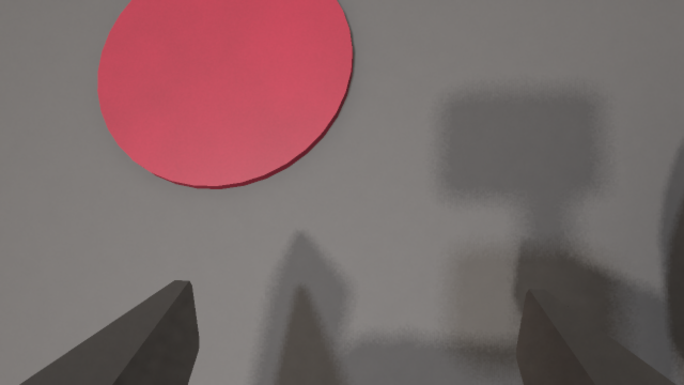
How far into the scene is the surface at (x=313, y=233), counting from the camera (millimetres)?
It's 184 mm away.
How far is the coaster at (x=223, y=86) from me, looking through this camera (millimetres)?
Roughly 199 mm.
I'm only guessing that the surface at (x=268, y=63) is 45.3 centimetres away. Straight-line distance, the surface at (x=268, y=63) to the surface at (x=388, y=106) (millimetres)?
47 mm
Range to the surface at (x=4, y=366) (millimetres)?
About 183 mm from the camera.
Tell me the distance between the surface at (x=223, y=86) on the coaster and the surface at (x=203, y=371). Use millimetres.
101 mm or so.
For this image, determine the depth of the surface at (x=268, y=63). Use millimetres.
About 200 mm.
